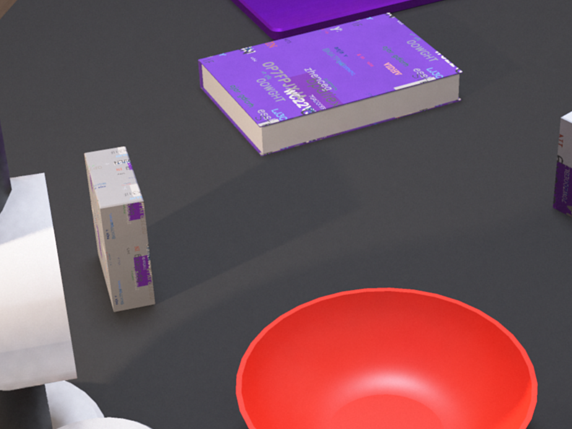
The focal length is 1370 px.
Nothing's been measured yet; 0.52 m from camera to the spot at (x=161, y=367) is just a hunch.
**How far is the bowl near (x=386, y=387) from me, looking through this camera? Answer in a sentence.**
The bowl near (x=386, y=387) is at a depth of 0.82 m.

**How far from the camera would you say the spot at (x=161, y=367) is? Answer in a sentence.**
The z-distance from the camera to the spot at (x=161, y=367) is 0.85 m.

